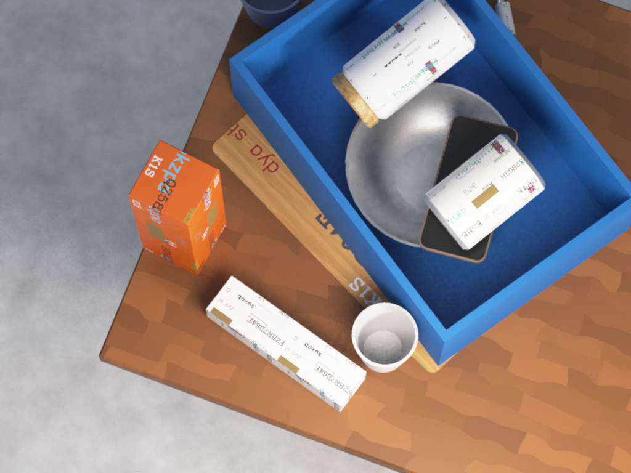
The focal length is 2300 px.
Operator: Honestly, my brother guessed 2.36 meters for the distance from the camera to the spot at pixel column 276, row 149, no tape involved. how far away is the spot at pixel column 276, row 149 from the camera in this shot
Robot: Looks like 2.52 meters.
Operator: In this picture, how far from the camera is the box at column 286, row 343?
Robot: I'd estimate 2.44 meters.
